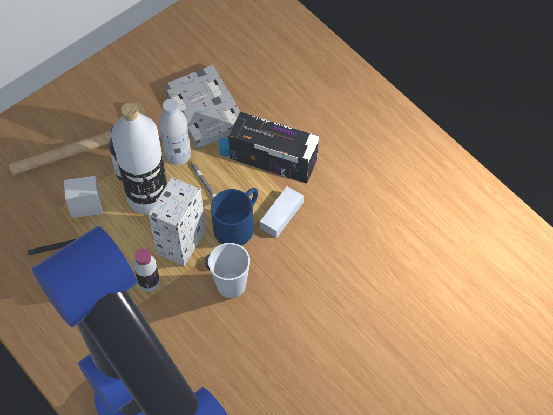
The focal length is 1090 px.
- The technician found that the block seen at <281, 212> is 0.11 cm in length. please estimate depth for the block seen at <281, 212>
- 2.22 m
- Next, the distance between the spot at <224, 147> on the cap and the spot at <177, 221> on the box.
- 0.3 m
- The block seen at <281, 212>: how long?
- That 0.11 cm doesn't fit this picture. I'd estimate 0.11 m.
